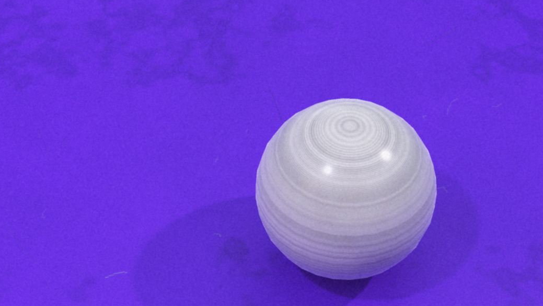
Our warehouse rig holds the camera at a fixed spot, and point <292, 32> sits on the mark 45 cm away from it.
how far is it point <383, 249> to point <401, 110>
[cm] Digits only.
9.4
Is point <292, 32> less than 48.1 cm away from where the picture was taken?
Yes
